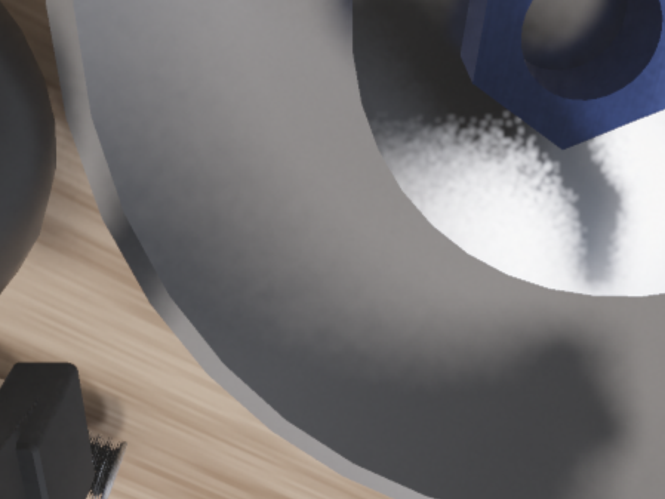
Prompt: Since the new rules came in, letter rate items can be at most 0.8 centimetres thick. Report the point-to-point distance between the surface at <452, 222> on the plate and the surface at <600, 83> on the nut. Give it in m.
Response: 0.031 m.

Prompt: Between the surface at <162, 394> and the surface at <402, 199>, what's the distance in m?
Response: 0.059 m.

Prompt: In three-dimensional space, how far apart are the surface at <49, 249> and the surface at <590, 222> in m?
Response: 0.086 m.

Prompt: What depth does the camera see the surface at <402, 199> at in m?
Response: 0.117 m.

